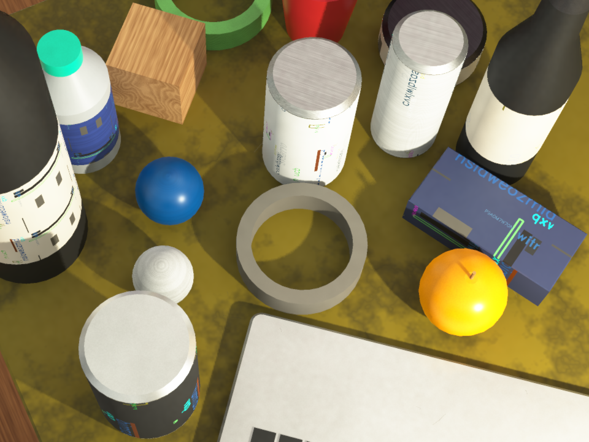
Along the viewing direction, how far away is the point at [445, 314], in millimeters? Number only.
760
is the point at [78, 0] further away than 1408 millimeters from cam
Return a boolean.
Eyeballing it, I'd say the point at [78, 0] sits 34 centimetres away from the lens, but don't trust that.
false
